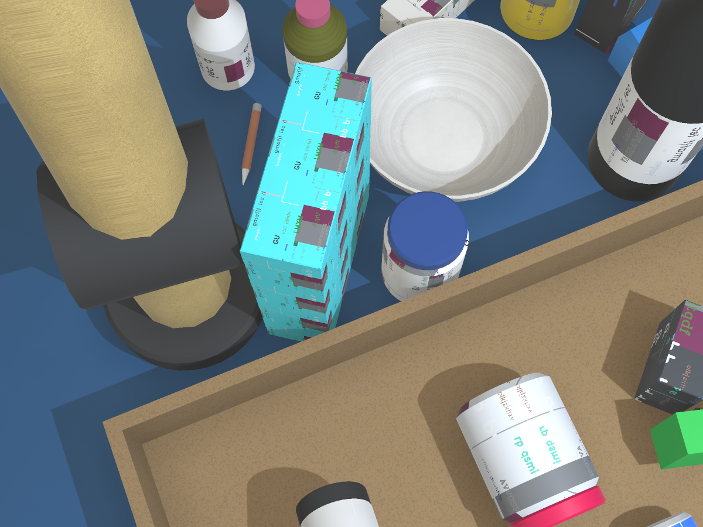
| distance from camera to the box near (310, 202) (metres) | 0.66 |
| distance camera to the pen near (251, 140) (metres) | 0.91 |
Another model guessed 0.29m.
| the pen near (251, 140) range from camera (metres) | 0.91 |
